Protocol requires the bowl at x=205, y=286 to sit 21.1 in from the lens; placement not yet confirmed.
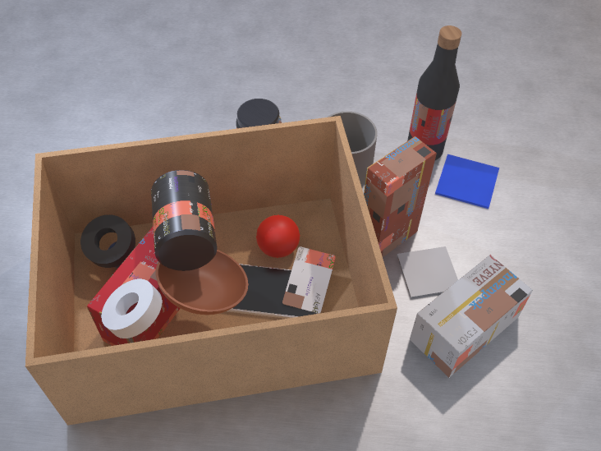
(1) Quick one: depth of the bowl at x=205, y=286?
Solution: 35.2 in
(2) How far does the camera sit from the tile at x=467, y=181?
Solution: 43.5 in
